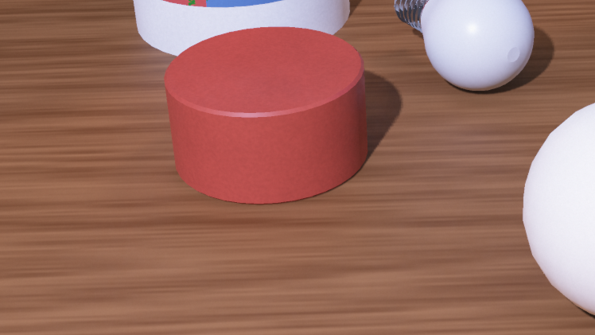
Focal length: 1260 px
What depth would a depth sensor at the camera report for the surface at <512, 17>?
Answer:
around 28.6 cm
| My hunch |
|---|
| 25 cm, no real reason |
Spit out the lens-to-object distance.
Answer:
around 28.6 cm
